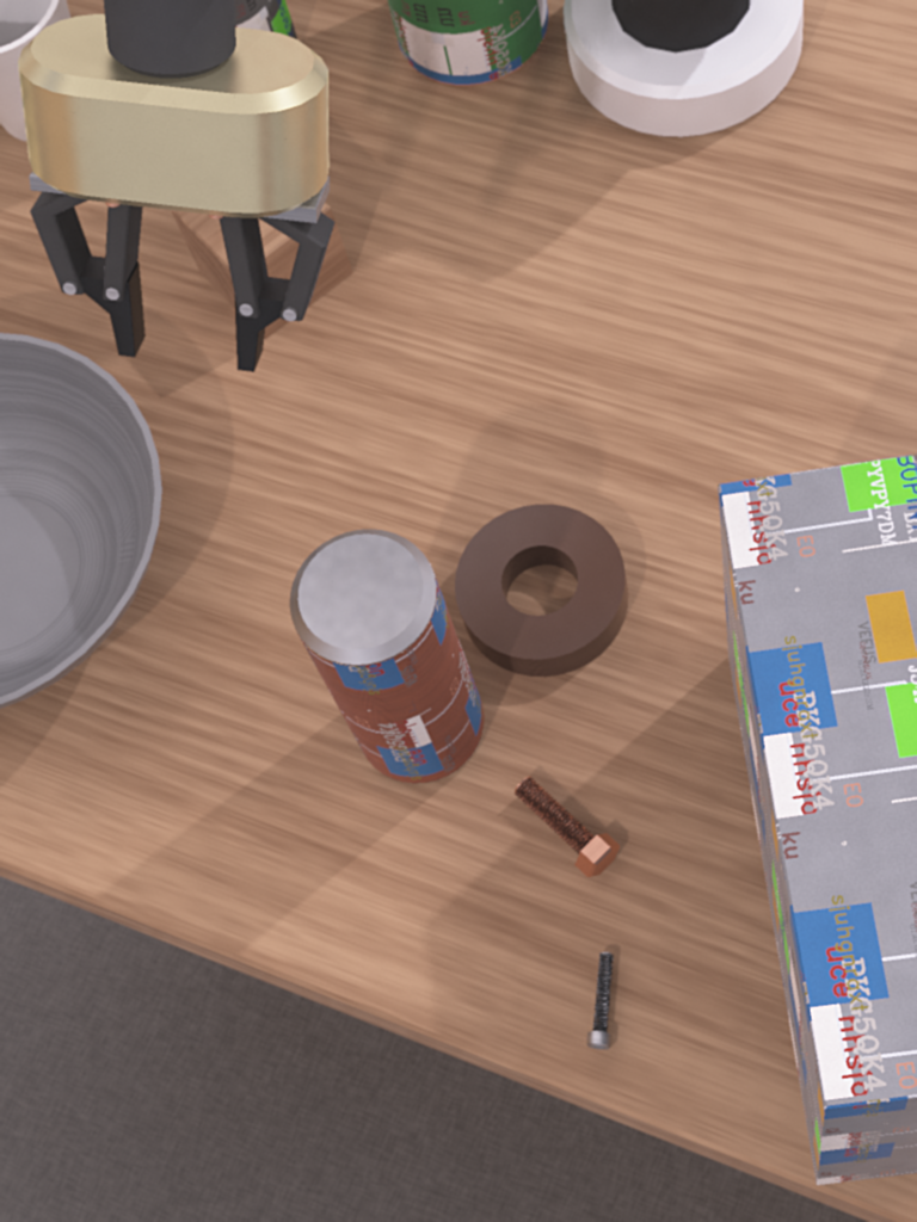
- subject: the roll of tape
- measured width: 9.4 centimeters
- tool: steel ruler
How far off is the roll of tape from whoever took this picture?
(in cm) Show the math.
Real size = 9.4 cm, as given
Edge pixels: (462, 617), (623, 563)
Size in the image = √((623 - 462)² + (617 - 563)²) = 170 px
Focal length ≈ 1990 px
Distance from the camera = focal length · real size / size in the image = 1990 · 9.4 / 170 = 110.0 cm
